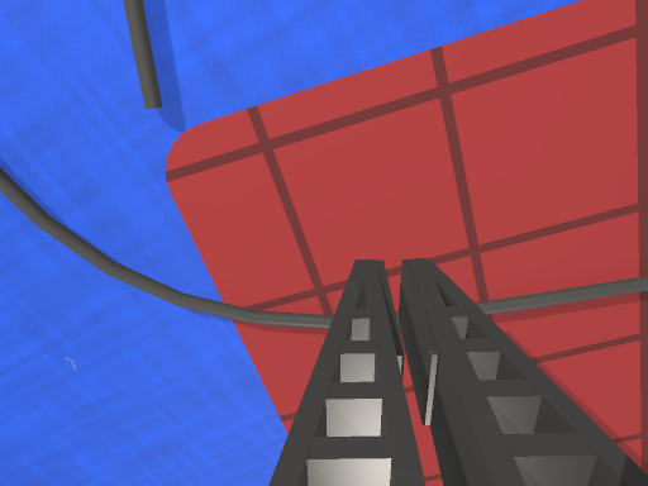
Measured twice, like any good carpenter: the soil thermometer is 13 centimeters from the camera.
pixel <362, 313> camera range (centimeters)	8
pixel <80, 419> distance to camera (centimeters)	16
